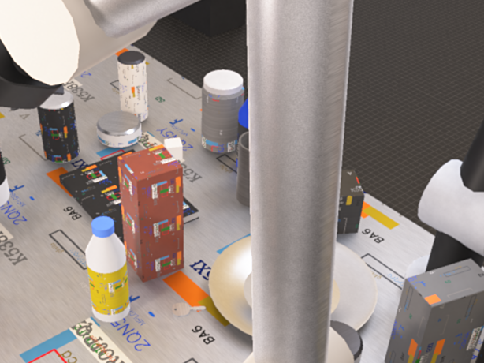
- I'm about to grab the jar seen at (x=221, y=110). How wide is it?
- roughly 6.6 cm
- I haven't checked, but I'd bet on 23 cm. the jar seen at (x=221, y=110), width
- roughly 6.6 cm
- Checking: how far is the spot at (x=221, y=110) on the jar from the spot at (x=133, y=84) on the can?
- roughly 19.6 cm
